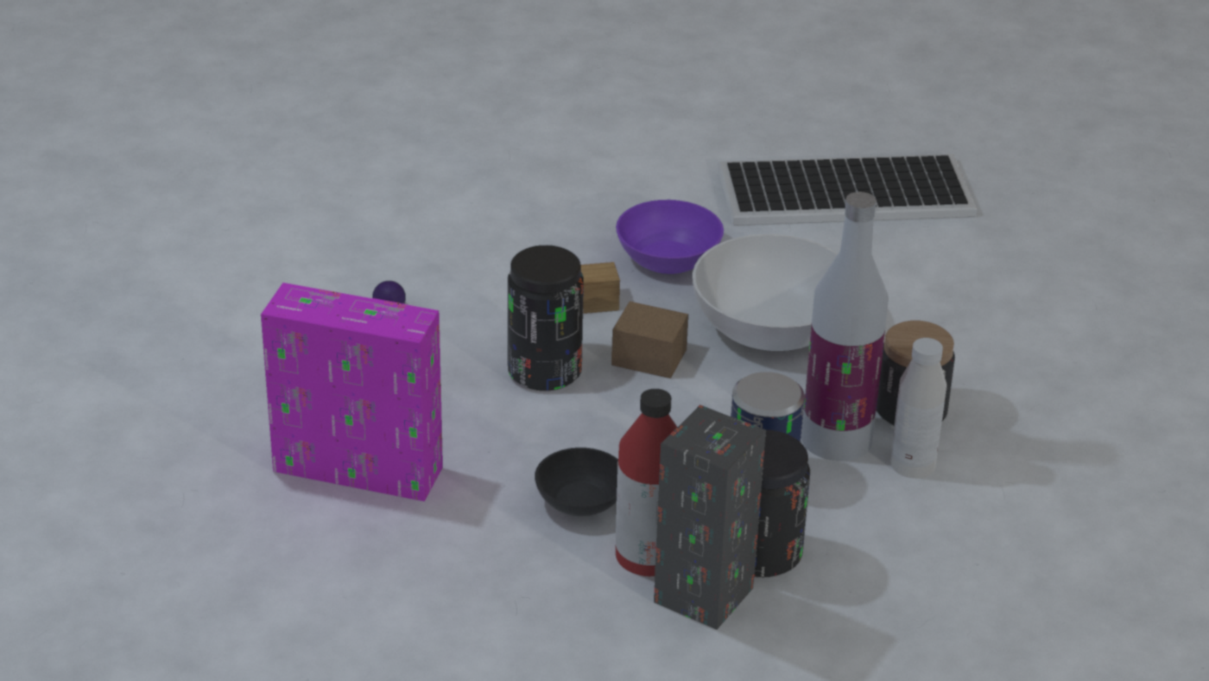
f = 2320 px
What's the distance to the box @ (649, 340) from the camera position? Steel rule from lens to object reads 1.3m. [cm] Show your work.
Distance ≈ 130.0 cm (your figure)
There's nothing to calculate: the depth is 130.0 cm.
